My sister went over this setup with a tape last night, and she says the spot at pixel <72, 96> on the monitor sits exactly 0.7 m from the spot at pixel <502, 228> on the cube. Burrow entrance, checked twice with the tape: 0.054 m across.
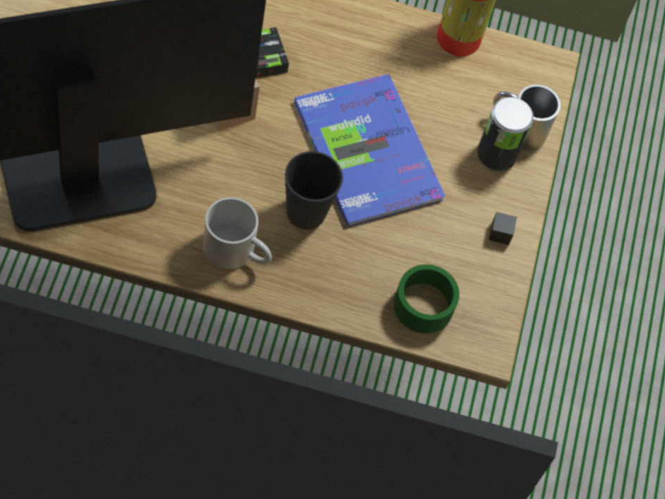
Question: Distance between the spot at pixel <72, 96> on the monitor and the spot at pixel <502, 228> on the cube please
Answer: 0.7 m

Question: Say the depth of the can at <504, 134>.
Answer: approximately 2.41 m

